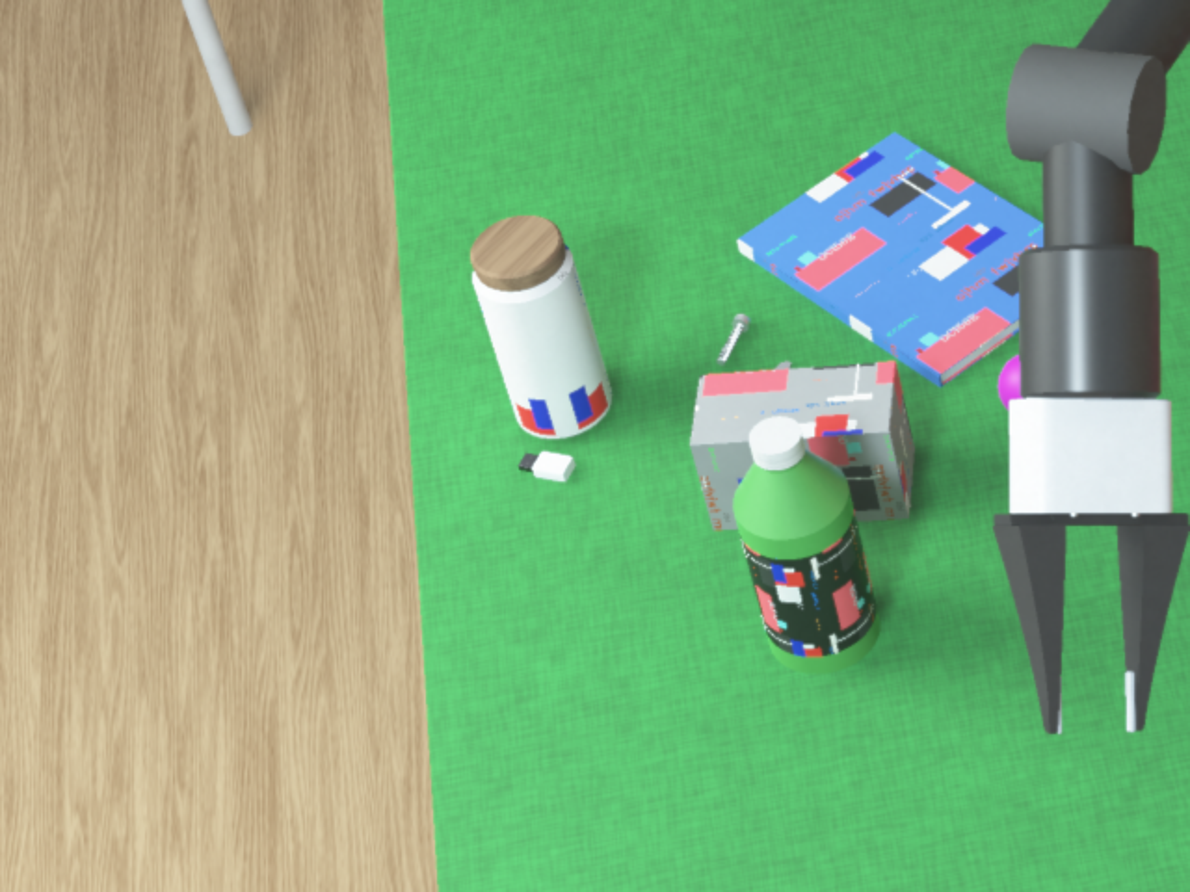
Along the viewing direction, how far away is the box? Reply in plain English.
Maybe 2.18 meters.
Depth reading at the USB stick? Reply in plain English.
That's 2.31 meters.
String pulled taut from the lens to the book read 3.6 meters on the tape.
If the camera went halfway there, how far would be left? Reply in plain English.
Going by the figure you gave, it's 1.8 meters.
